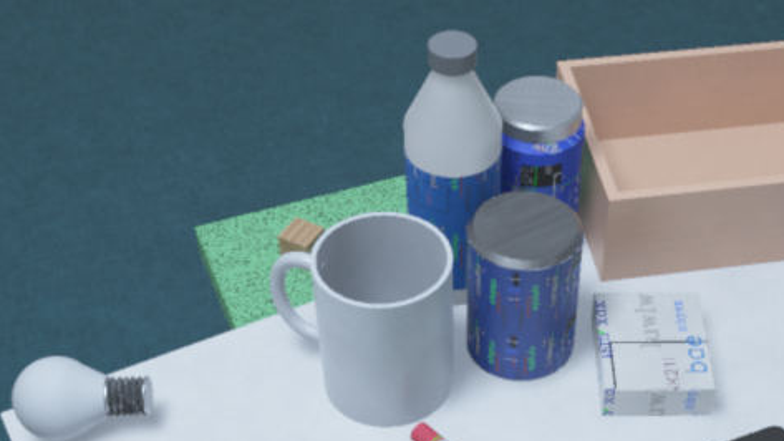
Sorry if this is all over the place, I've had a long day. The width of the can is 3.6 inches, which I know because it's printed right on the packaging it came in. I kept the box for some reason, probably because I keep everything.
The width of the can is 3.6 inches.
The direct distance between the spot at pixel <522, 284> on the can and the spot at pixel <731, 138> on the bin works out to 17 inches.
